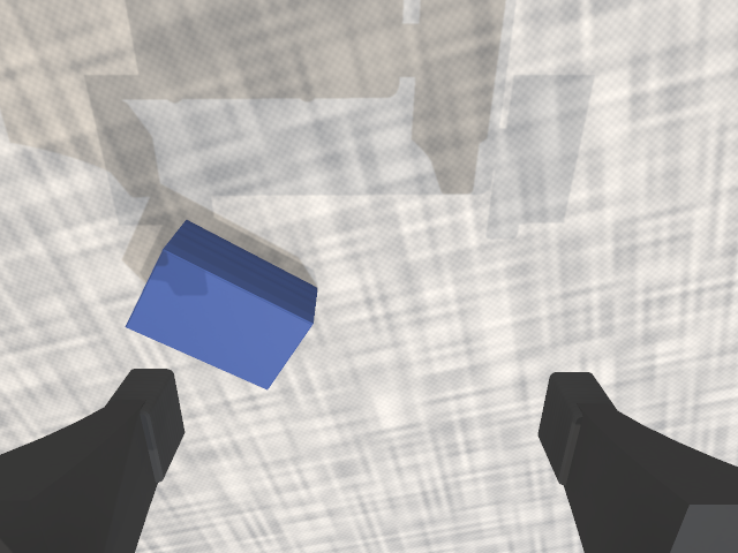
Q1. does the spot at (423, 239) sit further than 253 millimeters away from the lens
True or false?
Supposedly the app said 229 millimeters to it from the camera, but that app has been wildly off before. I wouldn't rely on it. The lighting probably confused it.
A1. False.

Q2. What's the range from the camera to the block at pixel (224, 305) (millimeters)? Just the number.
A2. 151

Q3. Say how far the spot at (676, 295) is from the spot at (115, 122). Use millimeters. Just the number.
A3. 199

